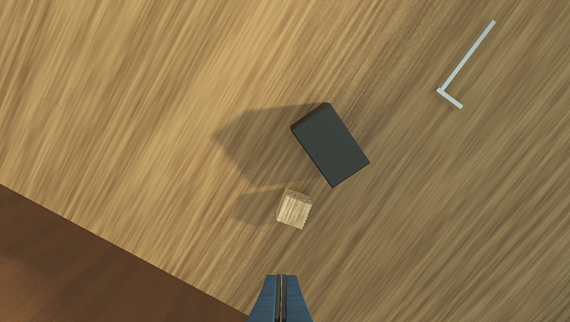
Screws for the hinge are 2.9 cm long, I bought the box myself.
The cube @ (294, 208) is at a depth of 29.8 cm.
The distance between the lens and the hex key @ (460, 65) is 29 cm.
